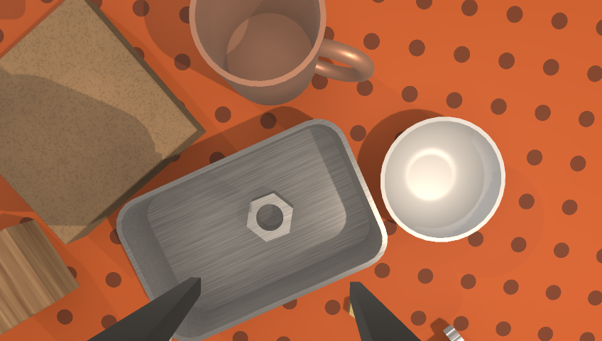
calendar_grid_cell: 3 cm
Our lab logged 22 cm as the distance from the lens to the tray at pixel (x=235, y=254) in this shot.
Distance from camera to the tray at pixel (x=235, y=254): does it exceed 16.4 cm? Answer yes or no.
Yes.
